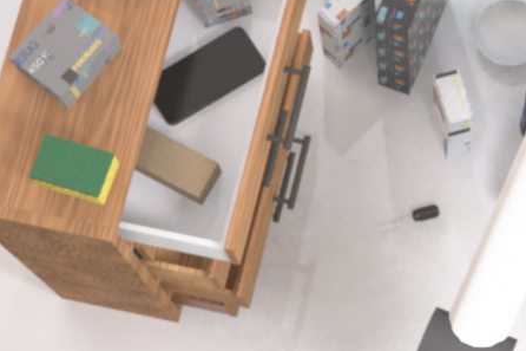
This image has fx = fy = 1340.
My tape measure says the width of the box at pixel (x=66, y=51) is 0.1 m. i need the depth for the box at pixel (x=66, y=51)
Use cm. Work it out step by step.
True size = 10.0 cm (as stated)
Endpoints: (37, 26), (95, 77)
Apparent size = sqrt((95 - 37)**2 + (77 - 26)**2) = 77 px
Depth = focal length * true size / apparent size = 1340 * 10.0 / 77 = 174.0 cm
